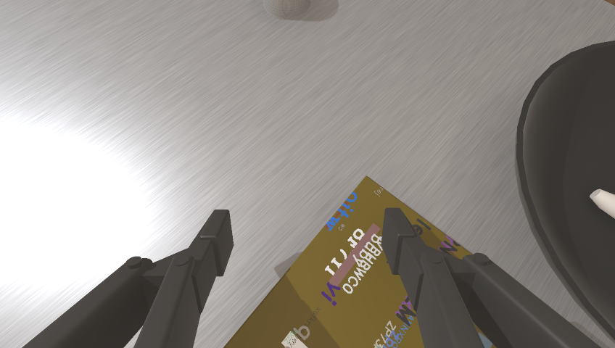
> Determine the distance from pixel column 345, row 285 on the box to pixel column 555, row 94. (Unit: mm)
161 mm
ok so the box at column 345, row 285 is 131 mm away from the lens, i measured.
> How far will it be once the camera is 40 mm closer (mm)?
91 mm
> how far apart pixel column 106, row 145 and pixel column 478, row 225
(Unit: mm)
218 mm
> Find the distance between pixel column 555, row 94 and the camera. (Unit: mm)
173 mm
